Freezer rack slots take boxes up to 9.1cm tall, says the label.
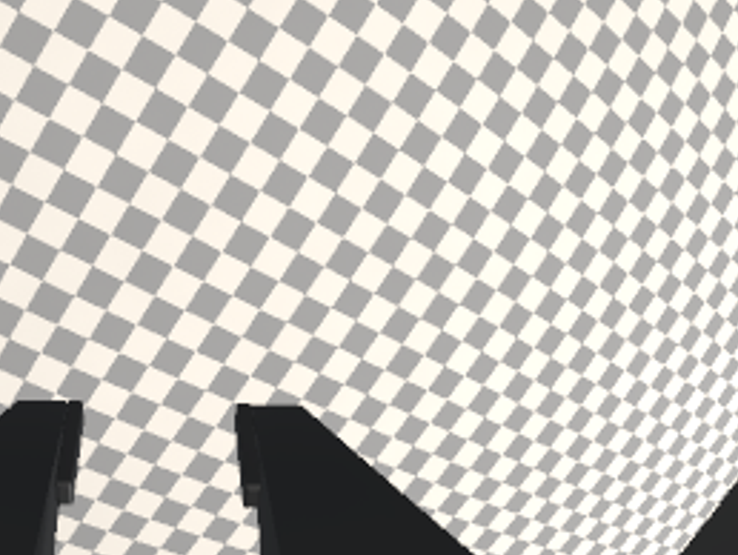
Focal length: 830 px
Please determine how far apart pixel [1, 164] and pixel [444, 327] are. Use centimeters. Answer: 20.4
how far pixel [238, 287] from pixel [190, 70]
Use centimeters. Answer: 8.9
